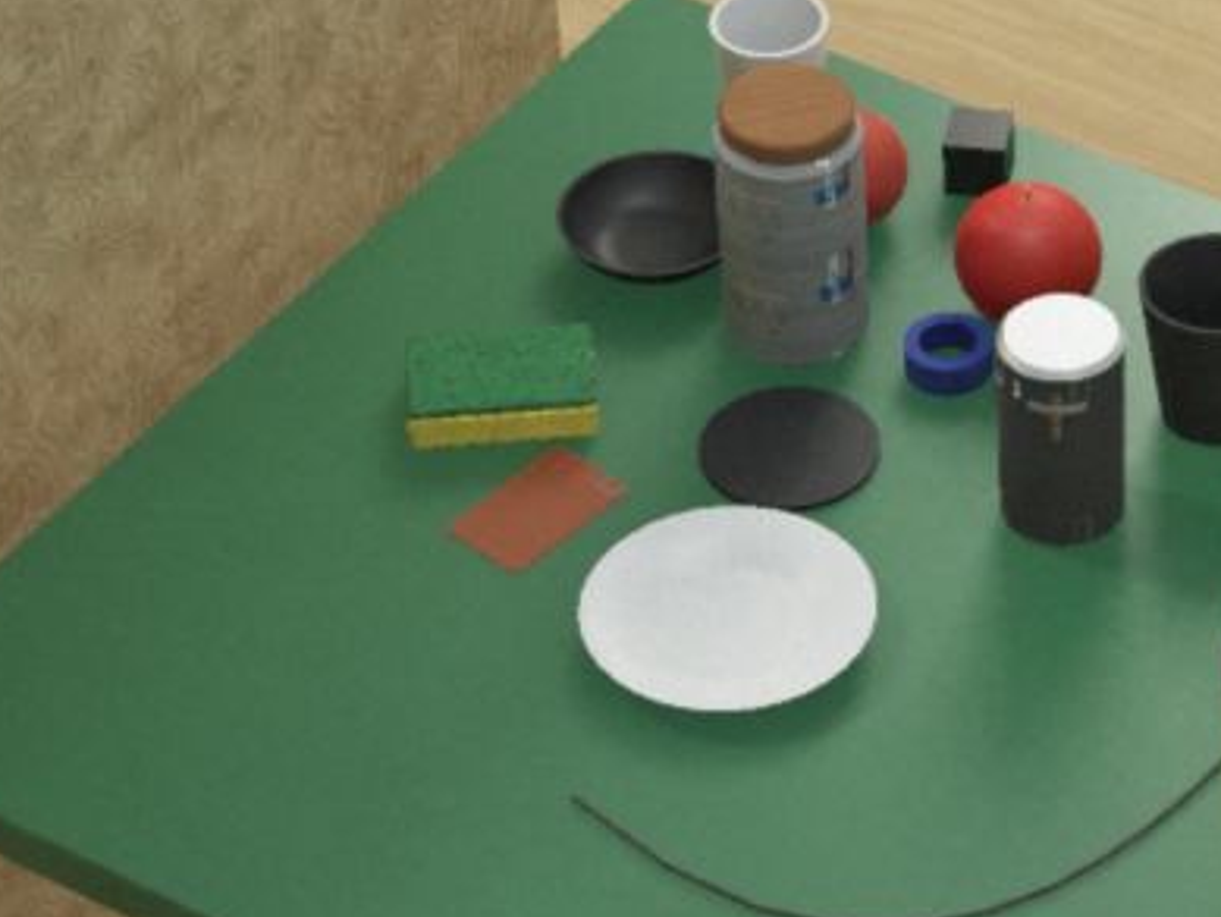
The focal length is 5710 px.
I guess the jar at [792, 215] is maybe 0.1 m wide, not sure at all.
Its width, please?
~0.08 m.
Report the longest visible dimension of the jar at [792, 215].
~0.16 m.
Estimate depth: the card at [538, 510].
~2.99 m.
